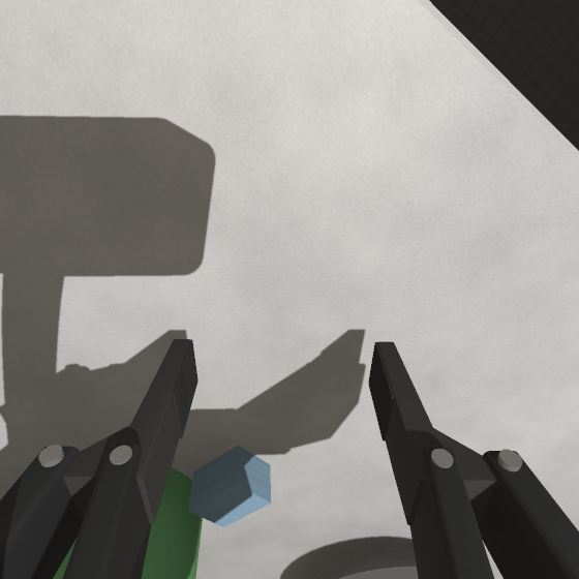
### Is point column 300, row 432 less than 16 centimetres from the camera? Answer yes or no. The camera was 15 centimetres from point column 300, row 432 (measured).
yes

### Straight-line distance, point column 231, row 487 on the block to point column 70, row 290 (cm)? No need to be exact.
Straight line: 9 centimetres.

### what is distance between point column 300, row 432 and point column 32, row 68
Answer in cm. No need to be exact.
13 centimetres

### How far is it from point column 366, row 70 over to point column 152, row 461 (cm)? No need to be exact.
It comes to 9 centimetres.

